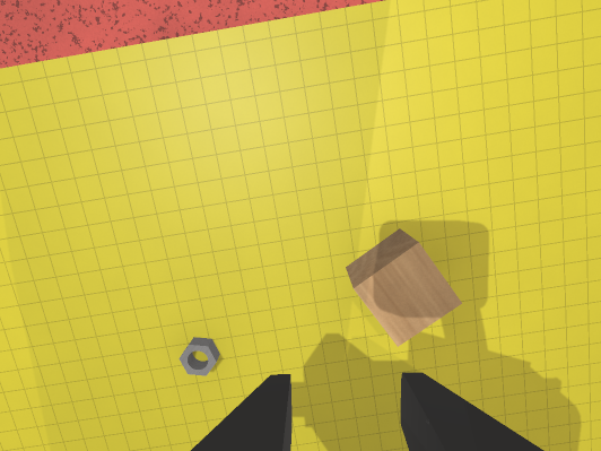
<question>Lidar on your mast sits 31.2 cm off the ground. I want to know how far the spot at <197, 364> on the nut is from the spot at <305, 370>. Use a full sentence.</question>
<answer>Taking depth into account, the spot at <197, 364> on the nut and the spot at <305, 370> are 5.5 cm apart.</answer>
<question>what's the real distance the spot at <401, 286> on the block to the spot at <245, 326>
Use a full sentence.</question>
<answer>The Euclidean distance from the spot at <401, 286> on the block to the spot at <245, 326> measures 8.3 cm.</answer>
